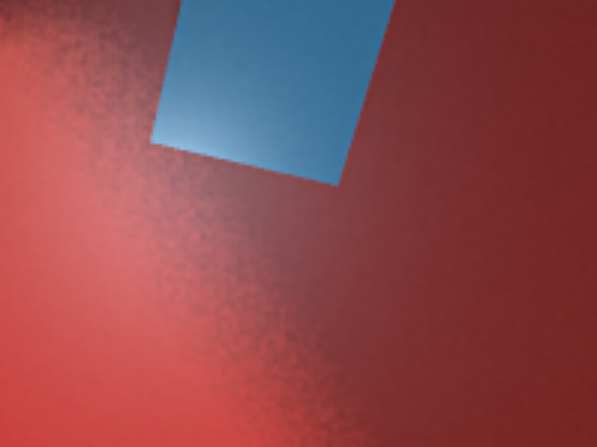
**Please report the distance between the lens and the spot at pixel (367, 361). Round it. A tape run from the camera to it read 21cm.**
21cm

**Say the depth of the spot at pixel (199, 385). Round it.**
About 21cm

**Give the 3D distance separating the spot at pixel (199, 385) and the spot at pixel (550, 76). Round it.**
About 10cm

